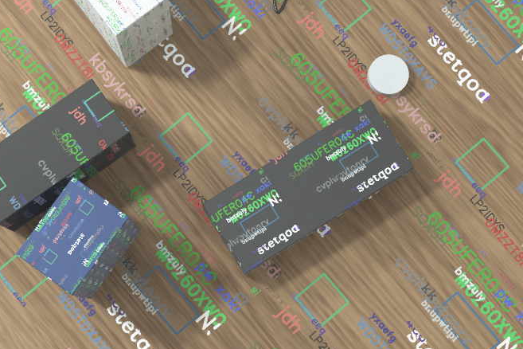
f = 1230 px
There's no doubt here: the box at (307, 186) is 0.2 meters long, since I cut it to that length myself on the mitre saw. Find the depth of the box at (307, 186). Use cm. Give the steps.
Physical span ≈ 20.0 cm (given)
Opposite edges: (222, 240), (391, 134)
Span in pixels = √((391 - 222)² + (240 - 134)²) = 199 px
Distance from the camera = focal length × physical span / span in pixels = 1230 × 20.0 / 199 = 123.6 cm
